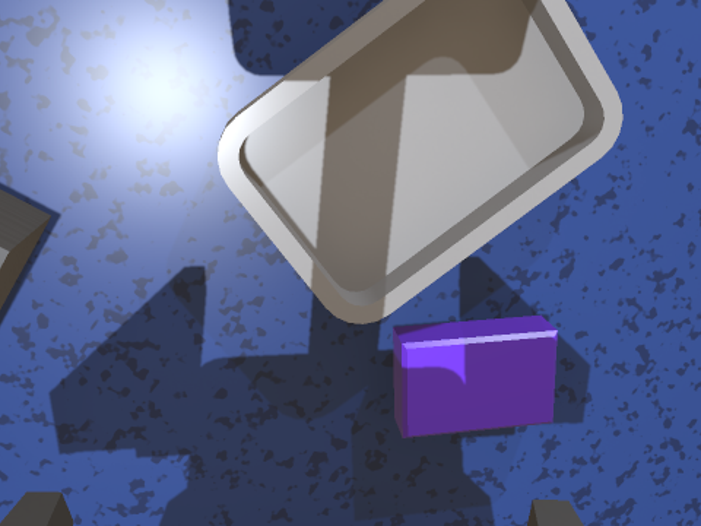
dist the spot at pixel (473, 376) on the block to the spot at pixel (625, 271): 0.058 meters.
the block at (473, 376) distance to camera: 0.206 meters.
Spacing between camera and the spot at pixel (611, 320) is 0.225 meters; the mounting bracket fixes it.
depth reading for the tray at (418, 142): 0.199 meters.
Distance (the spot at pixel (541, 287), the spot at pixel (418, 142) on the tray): 0.059 meters.
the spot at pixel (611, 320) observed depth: 0.225 meters.
